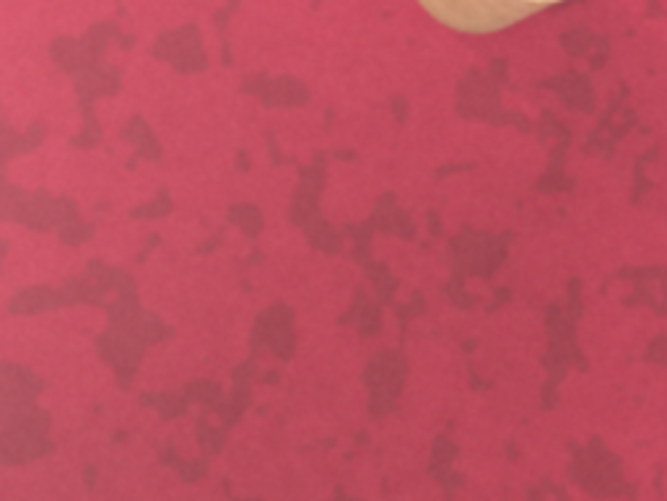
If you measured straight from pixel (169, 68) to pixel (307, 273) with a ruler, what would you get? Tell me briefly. Approximately 0.046 m.
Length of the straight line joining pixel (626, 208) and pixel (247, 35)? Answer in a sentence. I'd say 0.083 m.
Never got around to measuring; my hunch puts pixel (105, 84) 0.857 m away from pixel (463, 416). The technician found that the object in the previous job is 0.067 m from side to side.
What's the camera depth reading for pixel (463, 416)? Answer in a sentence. It's 0.326 m away.
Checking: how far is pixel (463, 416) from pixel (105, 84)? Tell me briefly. 0.092 m
